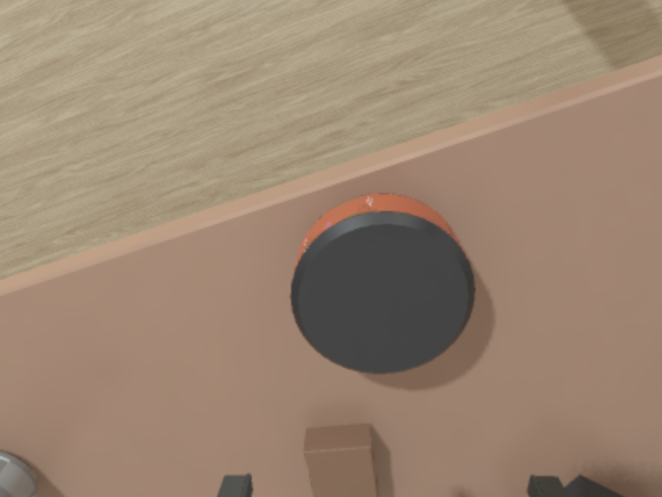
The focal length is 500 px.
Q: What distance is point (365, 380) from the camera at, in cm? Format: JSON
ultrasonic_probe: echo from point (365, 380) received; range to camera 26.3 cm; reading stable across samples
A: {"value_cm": 26.3}
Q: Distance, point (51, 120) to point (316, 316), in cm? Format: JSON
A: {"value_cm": 109.8}
